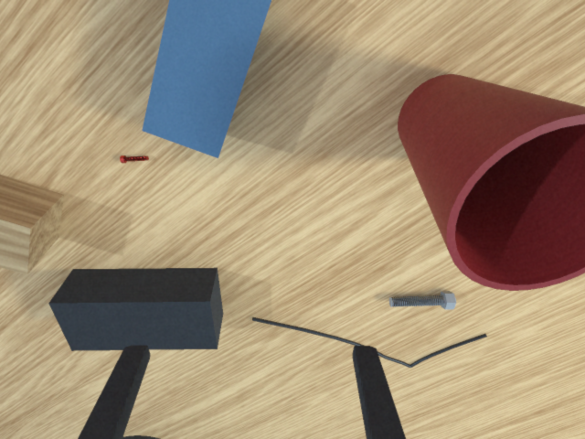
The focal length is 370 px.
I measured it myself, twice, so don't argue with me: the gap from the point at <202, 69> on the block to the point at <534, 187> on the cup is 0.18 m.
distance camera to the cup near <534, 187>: 0.194 m
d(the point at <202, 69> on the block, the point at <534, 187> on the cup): 0.18 m
